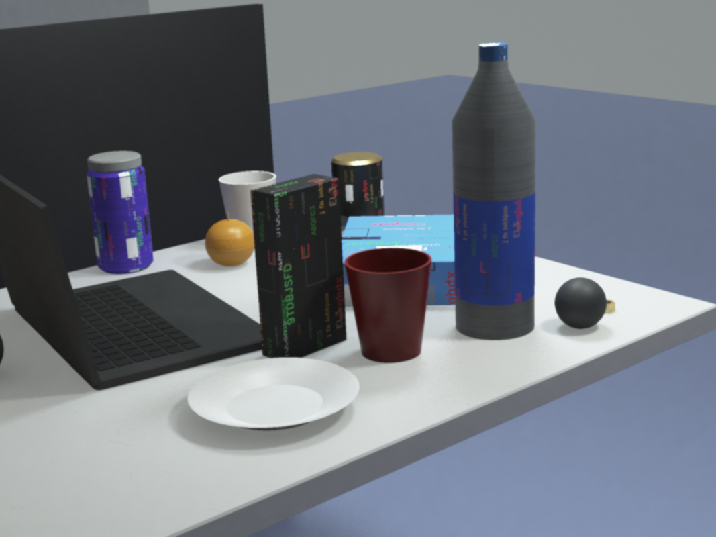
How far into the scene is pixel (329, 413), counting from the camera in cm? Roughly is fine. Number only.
102
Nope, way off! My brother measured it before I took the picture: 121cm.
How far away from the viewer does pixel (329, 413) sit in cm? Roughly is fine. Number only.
121
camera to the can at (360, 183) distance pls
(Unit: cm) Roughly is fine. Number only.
191
